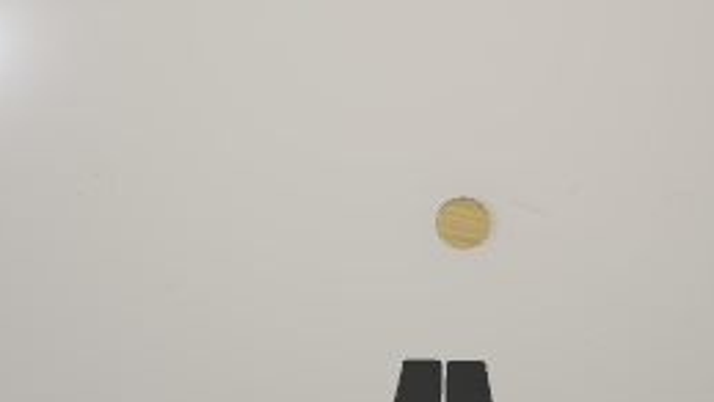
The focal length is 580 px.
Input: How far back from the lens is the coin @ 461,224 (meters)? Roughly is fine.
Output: roughly 0.19m
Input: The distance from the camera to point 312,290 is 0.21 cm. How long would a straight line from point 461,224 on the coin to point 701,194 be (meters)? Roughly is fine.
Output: roughly 0.09m
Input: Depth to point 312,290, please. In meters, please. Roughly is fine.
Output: It looks closer to 0.21m, so I'd double-check that 0.21 cm.
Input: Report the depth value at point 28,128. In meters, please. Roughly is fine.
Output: roughly 0.21m
